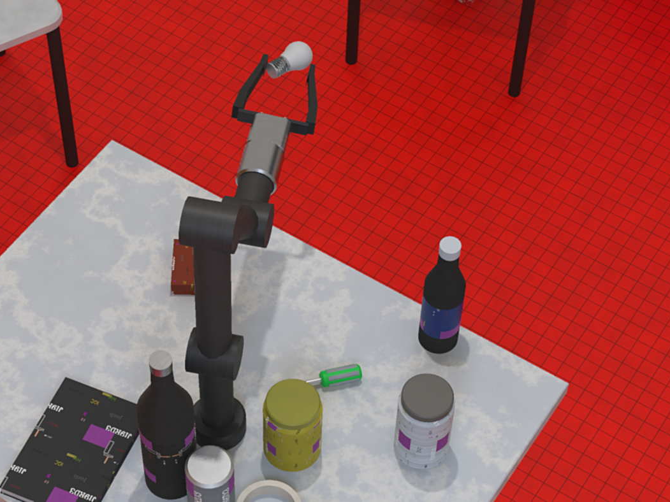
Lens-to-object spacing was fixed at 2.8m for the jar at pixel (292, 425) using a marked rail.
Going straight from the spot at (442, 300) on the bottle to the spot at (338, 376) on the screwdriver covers 0.23m.
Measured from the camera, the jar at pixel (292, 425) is 2.8m away.
